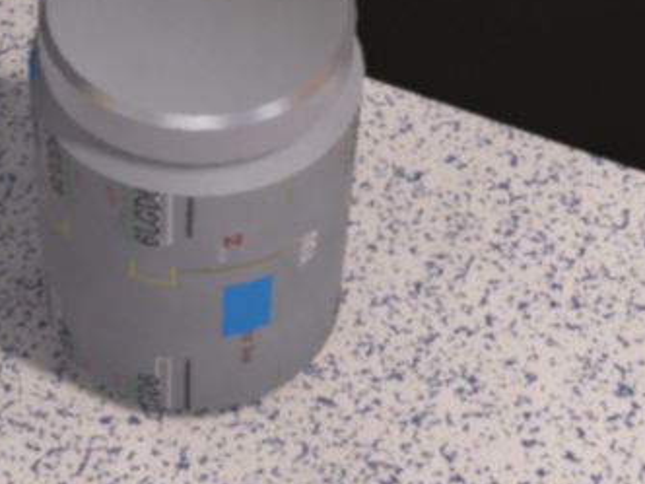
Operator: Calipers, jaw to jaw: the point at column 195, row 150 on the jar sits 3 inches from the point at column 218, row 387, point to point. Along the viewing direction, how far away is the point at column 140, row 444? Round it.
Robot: approximately 19 inches
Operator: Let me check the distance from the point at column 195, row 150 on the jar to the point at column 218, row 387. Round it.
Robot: 3 inches
